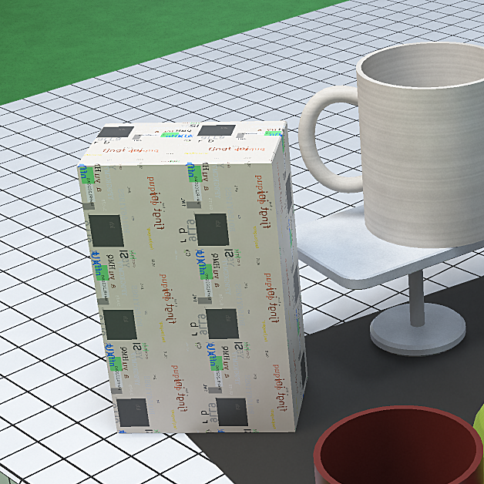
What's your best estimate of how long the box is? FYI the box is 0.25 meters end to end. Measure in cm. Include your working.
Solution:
Physical size = 25.0 cm (from the question)
No estimate is needed, so the answer is 25.0 cm.
